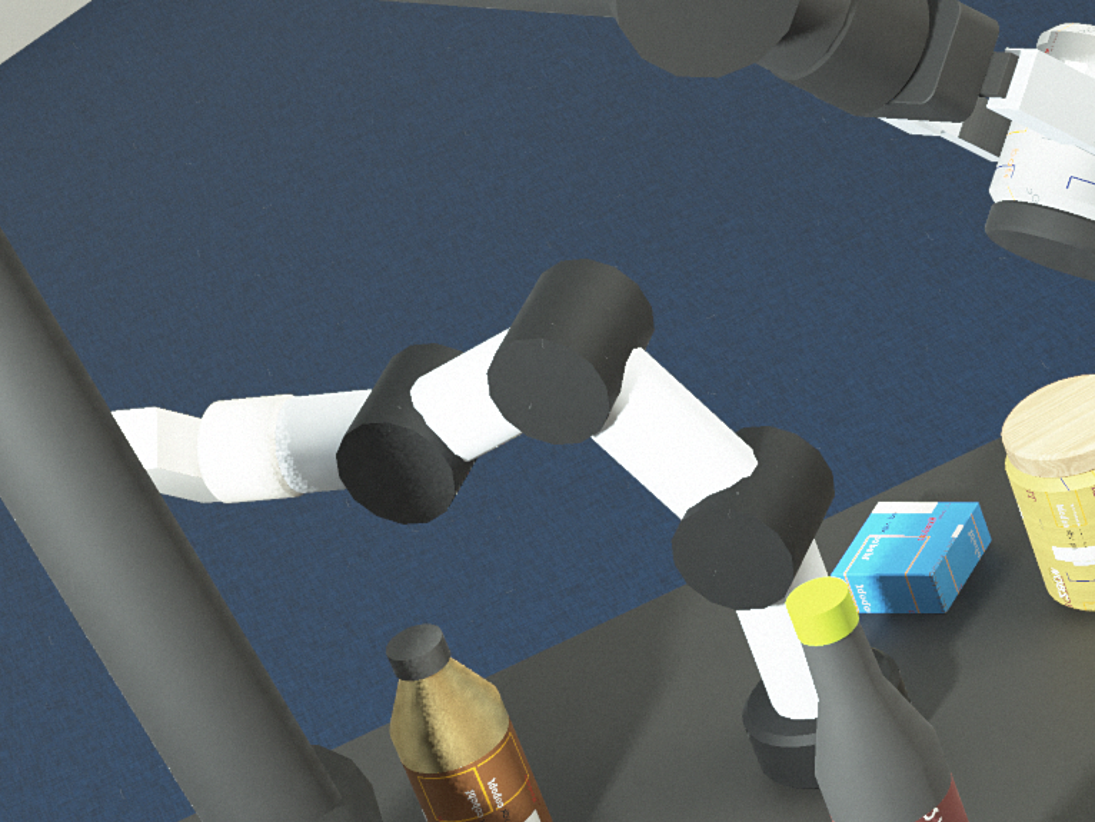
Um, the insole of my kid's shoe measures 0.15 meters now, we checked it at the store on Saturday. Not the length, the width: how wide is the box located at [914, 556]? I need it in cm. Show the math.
Distance: about 287.7 cm
Edge pixels: (844, 557), (979, 557)
Apparent span = 979 - 844 = 135 px
Focal length: about 5410 px
Real span = distance * apparent span / focal length = 287.7 * 135 / 5410 = 7.2 cm
